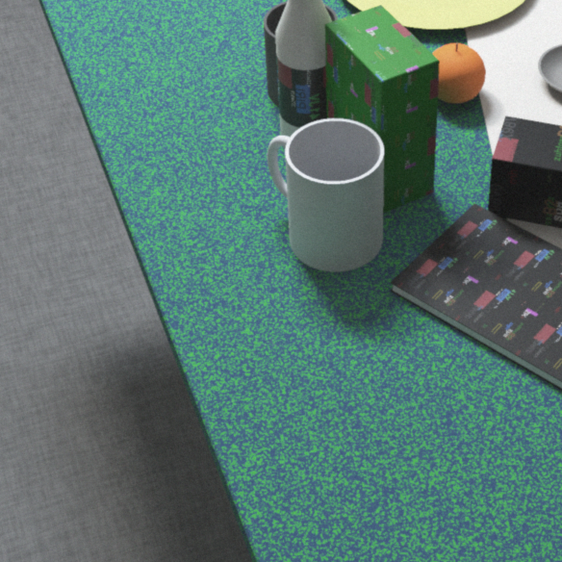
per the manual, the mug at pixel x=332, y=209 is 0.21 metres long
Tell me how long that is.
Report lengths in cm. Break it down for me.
Physical span ≈ 21.0 cm (from the question)
So the length is 21.0 cm.
